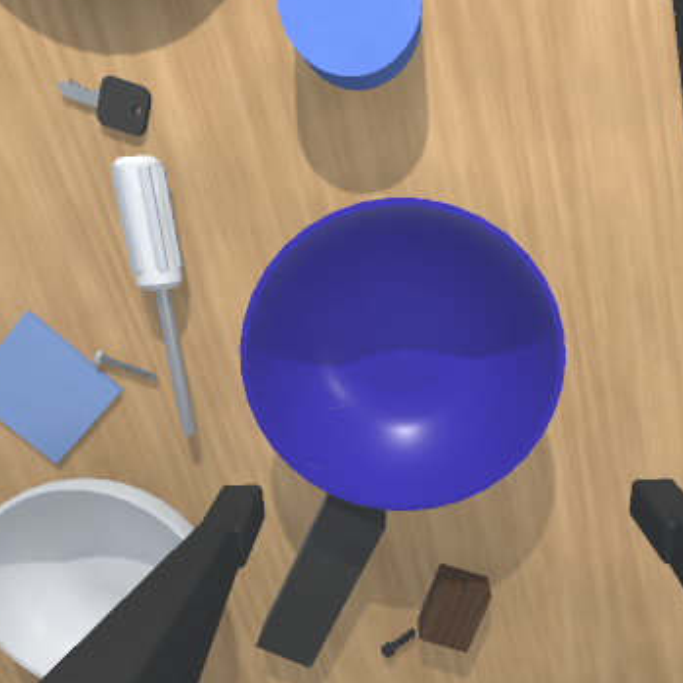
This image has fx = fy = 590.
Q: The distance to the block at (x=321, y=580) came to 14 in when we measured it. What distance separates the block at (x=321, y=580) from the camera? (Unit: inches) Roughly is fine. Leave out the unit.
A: 14
